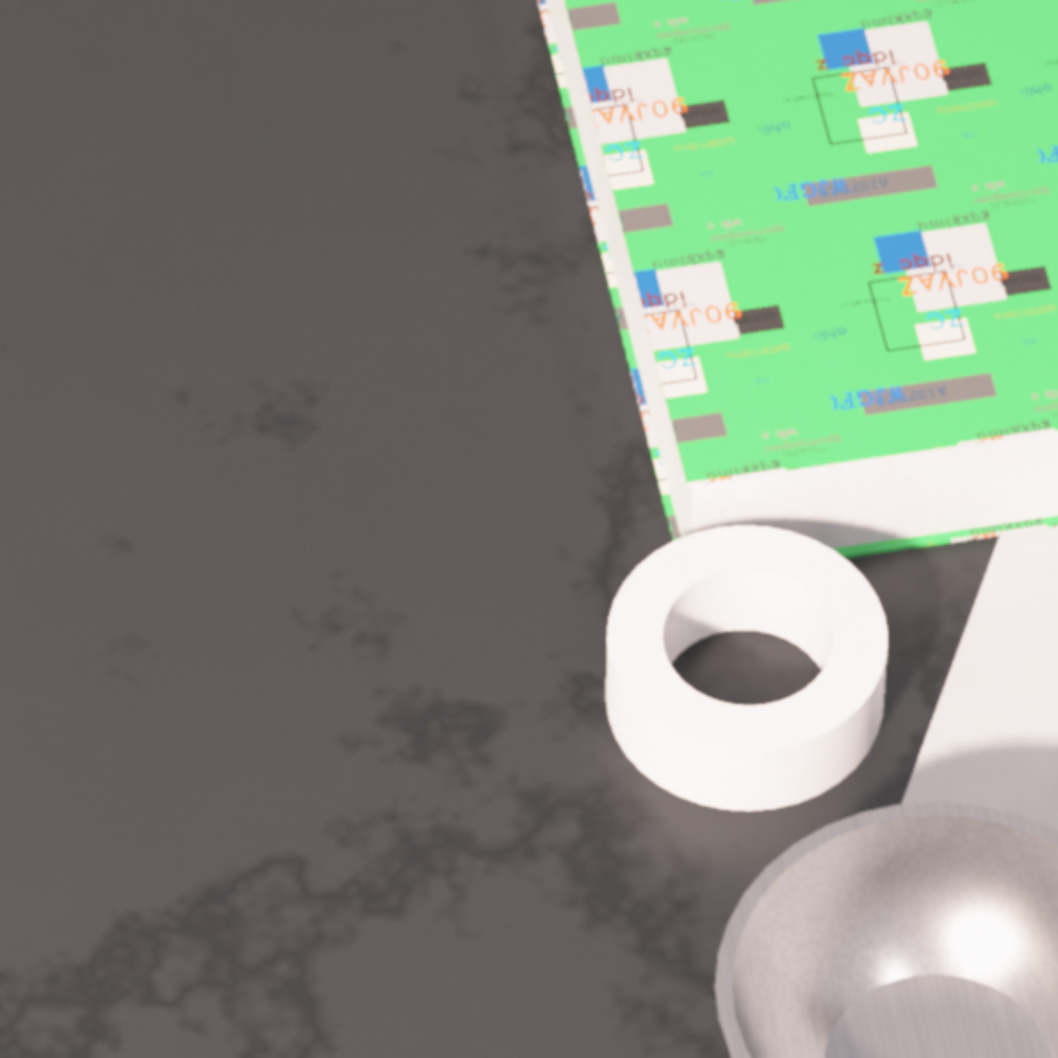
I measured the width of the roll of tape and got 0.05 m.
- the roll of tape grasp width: 0.05 m
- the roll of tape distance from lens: 1.59 m
